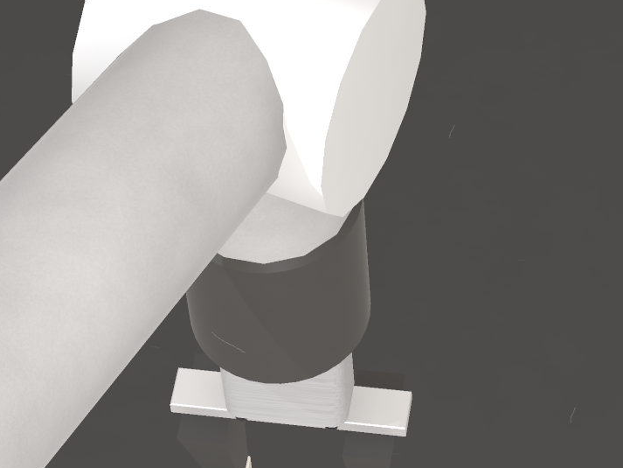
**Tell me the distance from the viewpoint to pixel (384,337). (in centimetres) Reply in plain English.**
About 253.9 centimeters.

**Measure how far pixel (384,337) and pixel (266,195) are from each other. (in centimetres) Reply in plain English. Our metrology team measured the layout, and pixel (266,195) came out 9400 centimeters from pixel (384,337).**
It looks closer to 167.1 centimeters, so I'd double-check that 9400 centimeters.

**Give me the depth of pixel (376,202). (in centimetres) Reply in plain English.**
Close to 264.4 centimeters.

